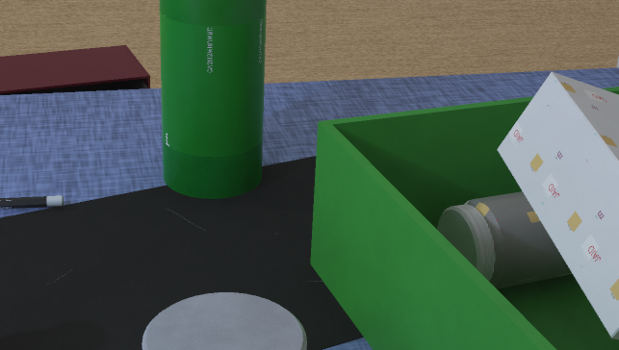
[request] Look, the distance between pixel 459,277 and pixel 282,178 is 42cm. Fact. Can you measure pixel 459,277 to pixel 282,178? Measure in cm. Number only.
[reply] 42
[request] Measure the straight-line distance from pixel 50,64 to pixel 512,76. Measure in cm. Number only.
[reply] 161.1
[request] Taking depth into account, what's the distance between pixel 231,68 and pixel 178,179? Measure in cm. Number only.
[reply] 13
